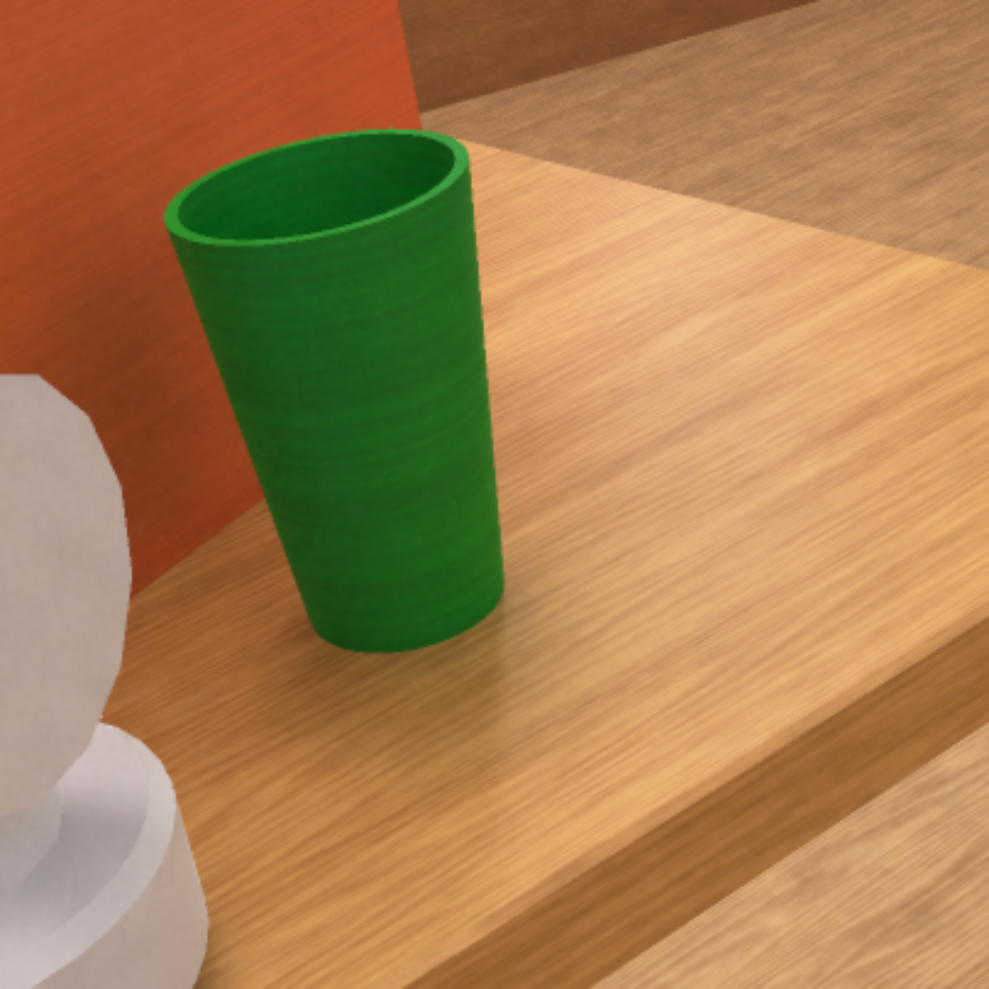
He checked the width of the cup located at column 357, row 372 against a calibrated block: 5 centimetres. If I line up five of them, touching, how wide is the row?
25 centimetres

